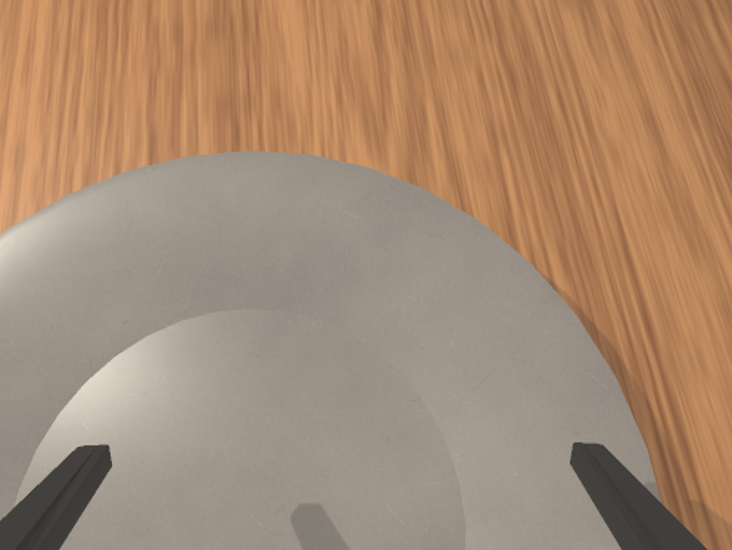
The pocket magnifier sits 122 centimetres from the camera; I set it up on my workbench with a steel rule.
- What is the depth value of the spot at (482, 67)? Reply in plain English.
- The camera sees the spot at (482, 67) at a depth of 18.1 centimetres.
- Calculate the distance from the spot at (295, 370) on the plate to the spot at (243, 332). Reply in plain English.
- Going straight from the spot at (295, 370) on the plate to the spot at (243, 332) covers 1.8 centimetres.
